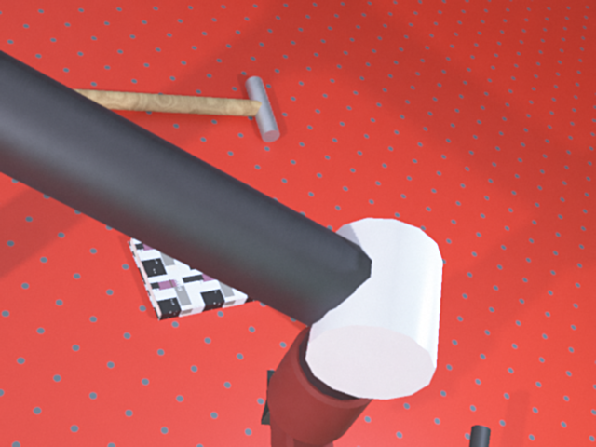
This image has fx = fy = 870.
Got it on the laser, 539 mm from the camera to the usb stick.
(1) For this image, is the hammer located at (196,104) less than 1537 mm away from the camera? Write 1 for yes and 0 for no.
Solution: 1
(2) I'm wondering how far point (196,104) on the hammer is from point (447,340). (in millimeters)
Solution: 486
